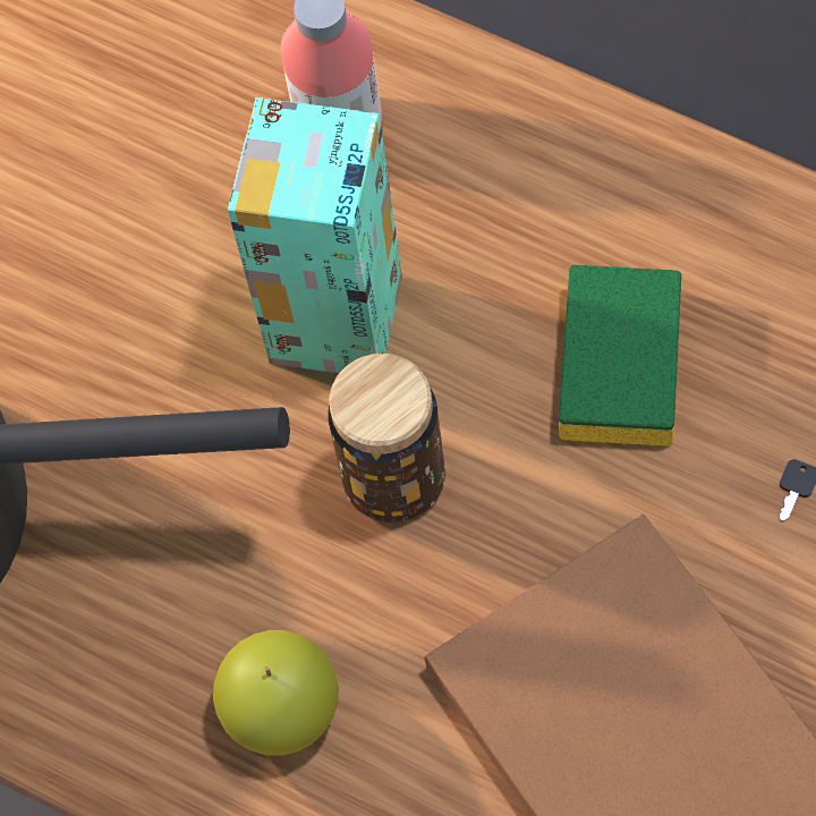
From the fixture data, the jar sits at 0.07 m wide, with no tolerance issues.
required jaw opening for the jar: 0.07 m
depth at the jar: 1.47 m
